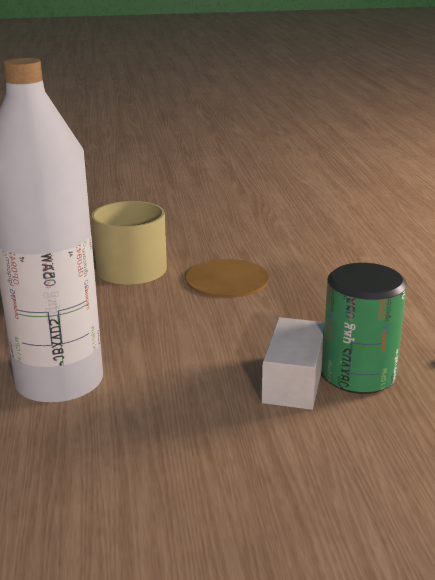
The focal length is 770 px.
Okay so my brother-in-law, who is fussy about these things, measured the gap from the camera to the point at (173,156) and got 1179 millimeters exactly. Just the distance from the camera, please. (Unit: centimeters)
117.9
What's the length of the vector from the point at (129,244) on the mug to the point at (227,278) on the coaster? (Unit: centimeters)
10.5
